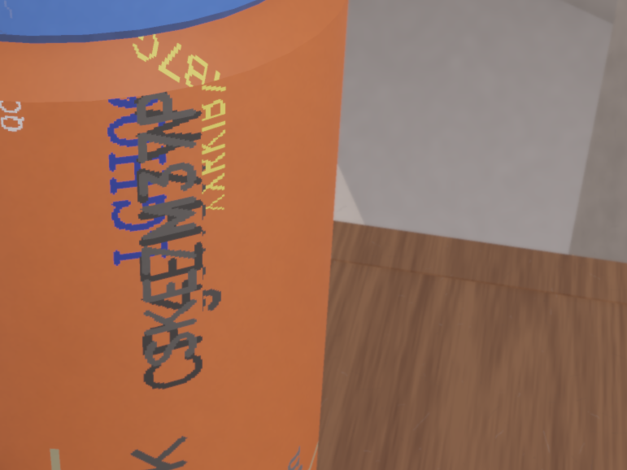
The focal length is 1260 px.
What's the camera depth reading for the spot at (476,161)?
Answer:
about 2960mm
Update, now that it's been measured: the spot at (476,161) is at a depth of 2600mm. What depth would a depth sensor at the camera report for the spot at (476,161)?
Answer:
2600mm
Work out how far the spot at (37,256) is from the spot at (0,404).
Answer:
about 23mm
